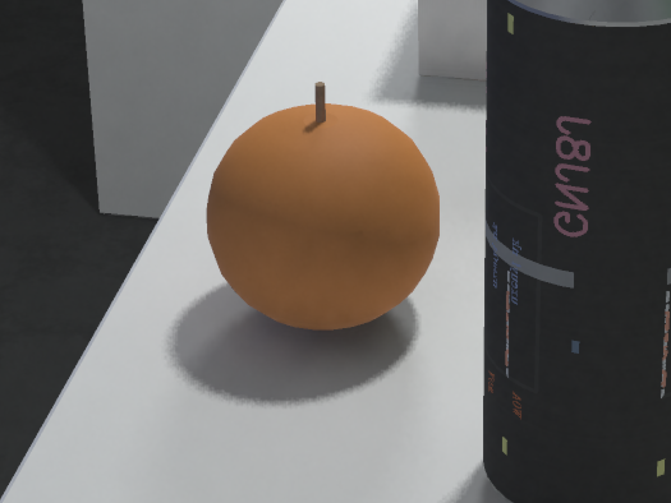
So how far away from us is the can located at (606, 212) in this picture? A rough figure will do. About 53 cm from the camera.
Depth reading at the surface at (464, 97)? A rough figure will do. Maybe 76 cm.
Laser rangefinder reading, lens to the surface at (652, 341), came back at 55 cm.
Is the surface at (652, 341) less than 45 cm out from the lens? Nope.
